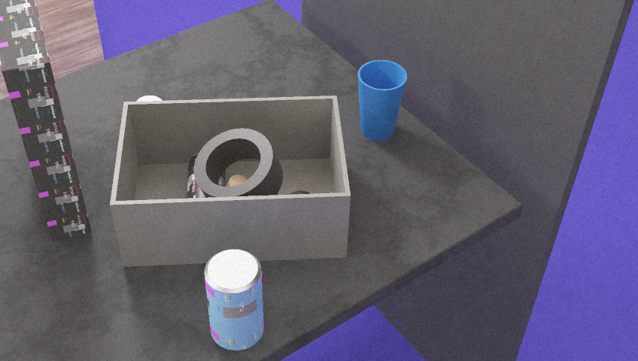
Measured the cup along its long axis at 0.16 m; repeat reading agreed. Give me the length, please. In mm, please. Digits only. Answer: 160
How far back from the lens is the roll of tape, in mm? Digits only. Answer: 1520
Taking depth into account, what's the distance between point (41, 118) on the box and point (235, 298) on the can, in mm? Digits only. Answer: 420
